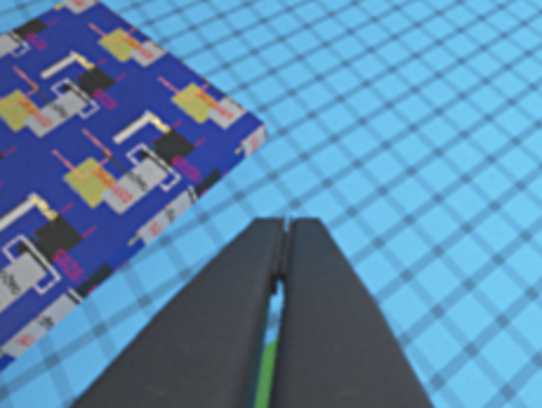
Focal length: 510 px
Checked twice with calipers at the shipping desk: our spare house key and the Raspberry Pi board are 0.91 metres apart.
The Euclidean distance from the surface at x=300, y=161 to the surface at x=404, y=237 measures 0.07 metres.
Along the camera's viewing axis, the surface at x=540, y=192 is 0.27 metres out.
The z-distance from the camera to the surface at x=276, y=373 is 0.08 metres.
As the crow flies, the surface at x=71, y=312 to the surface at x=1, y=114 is 0.12 metres.
